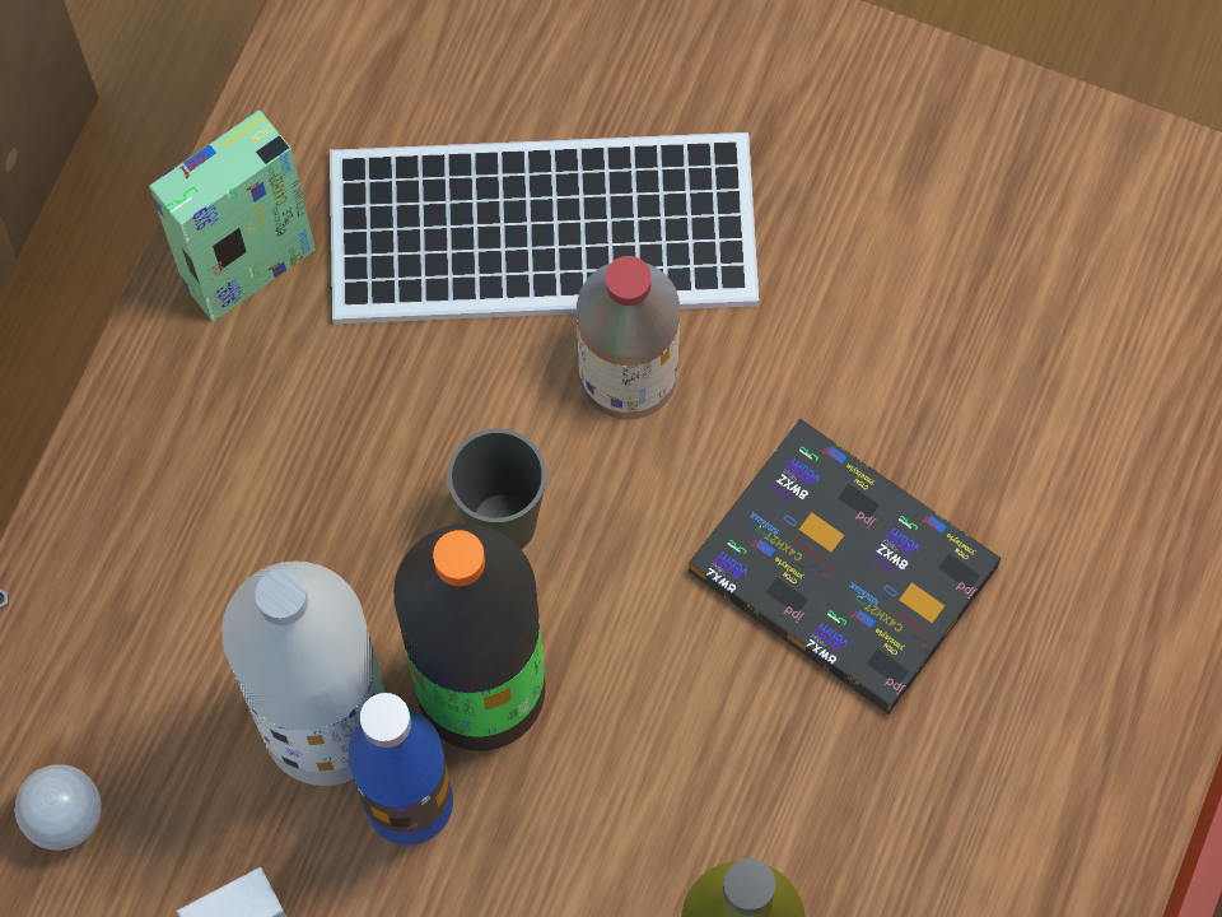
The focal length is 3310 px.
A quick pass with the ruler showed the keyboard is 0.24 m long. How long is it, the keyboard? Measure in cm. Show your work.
Actual size = 24.0 cm (your figure)
Answer: 24.0 cm
